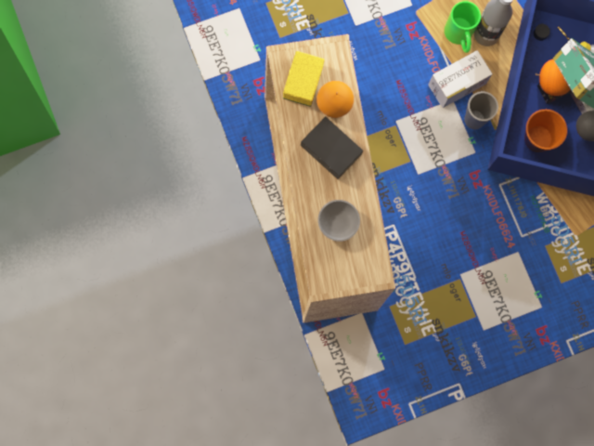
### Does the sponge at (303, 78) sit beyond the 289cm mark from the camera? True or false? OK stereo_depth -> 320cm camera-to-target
true

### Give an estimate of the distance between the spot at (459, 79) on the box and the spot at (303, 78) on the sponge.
about 64cm

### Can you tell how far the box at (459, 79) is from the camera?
about 364cm

